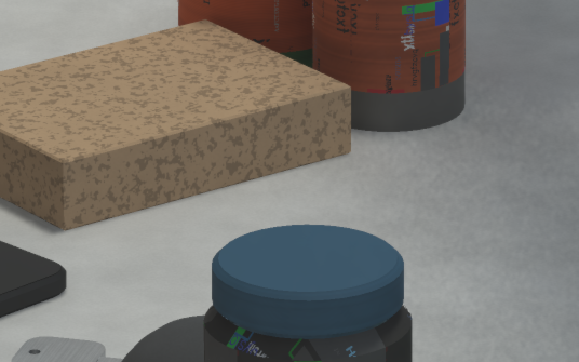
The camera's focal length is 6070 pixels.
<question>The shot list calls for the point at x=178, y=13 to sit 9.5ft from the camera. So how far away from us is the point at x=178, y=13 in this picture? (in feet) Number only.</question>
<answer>7.5</answer>
